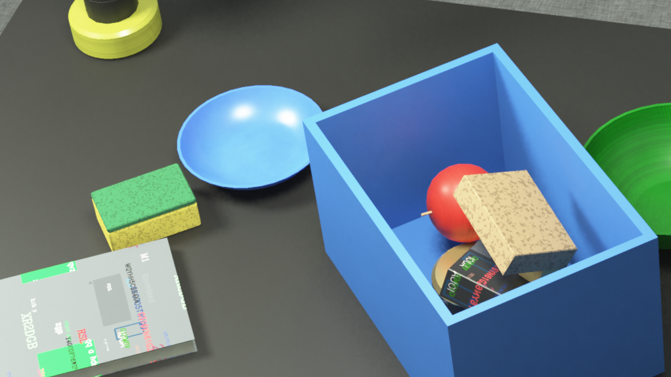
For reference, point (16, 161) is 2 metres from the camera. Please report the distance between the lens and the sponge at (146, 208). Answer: About 1.9 metres.
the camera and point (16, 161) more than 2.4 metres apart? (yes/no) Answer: No.
